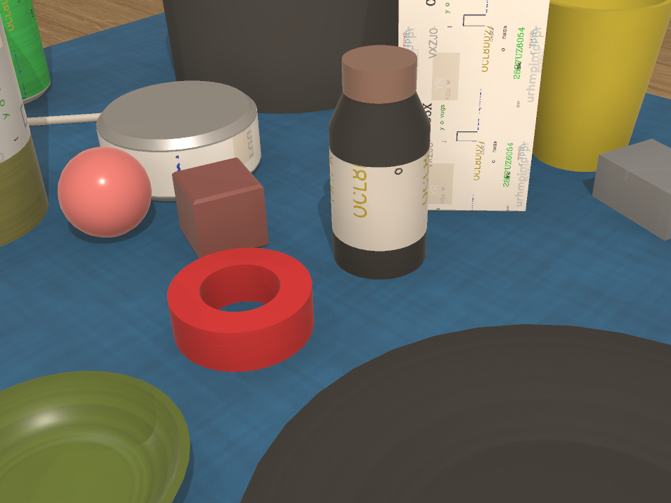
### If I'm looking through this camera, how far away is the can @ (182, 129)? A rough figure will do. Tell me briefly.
Around 41 cm.

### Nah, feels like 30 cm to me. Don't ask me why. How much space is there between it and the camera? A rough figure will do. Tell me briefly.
Around 41 cm.

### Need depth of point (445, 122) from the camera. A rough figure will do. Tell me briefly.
The camera is 38 cm from point (445, 122).

